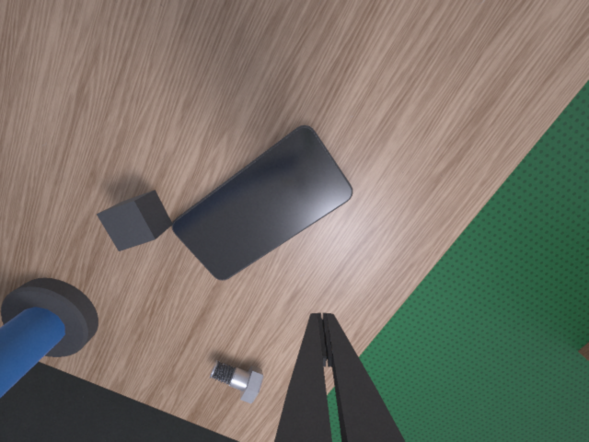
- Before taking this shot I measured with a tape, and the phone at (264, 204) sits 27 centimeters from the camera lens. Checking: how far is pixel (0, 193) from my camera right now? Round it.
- 28 centimeters
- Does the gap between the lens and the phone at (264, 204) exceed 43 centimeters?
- no
